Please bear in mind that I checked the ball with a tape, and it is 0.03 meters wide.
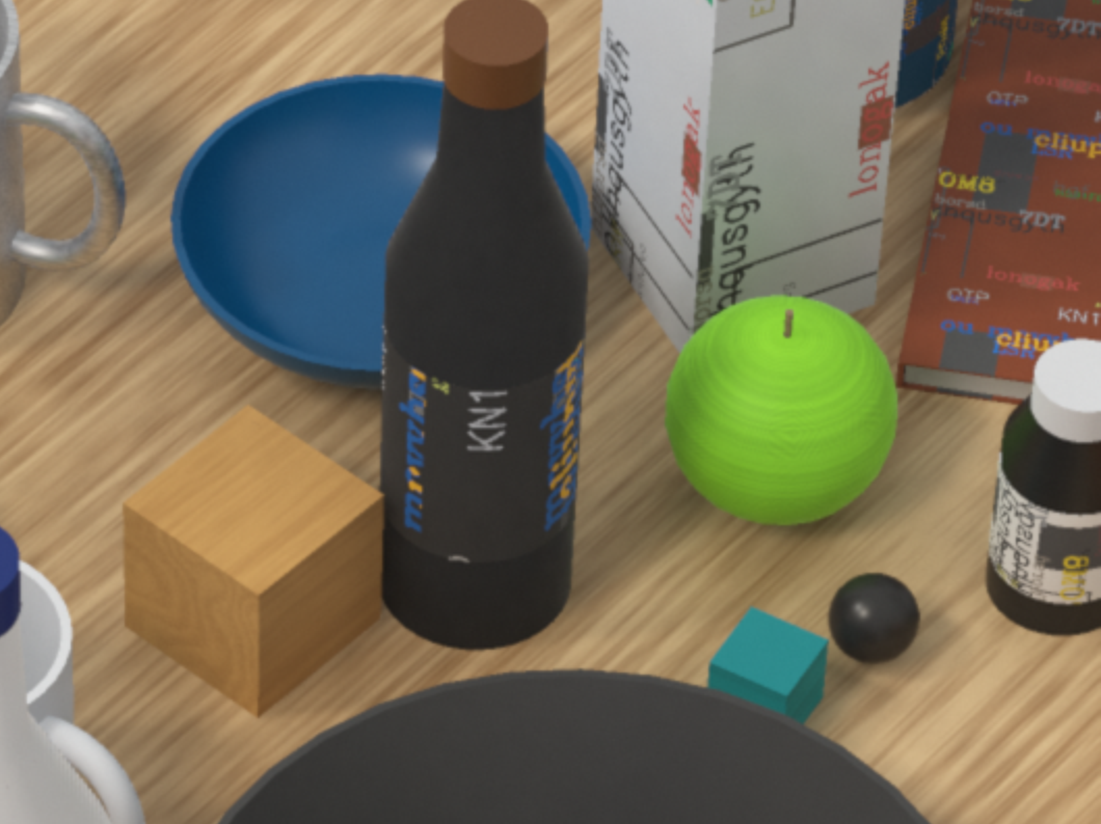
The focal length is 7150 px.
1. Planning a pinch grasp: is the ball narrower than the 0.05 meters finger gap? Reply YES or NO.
YES.
